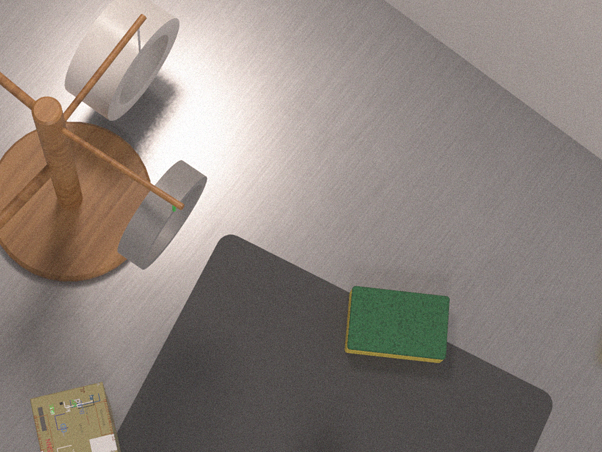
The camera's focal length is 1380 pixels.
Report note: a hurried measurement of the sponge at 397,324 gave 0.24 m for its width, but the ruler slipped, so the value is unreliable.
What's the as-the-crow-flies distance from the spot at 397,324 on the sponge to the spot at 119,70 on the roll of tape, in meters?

0.35

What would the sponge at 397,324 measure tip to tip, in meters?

0.09

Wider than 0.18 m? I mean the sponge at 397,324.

No

